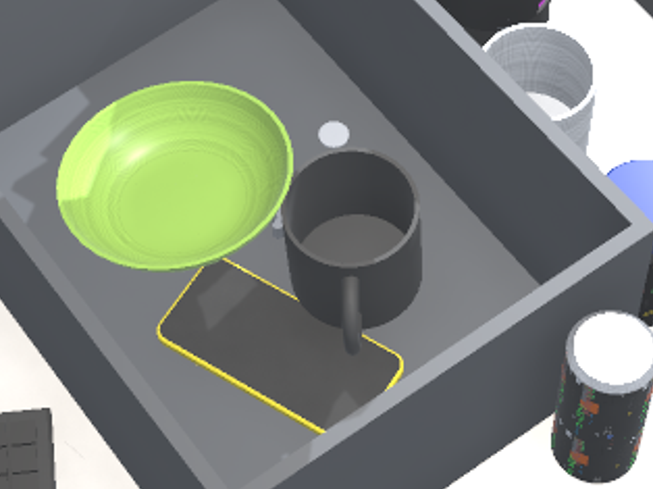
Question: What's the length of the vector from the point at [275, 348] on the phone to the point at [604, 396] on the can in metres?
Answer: 0.24 m.

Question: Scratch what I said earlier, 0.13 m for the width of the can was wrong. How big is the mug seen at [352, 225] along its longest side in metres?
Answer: 0.13 m.

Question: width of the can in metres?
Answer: 0.05 m.

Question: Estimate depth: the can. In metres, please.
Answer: 1.22 m.

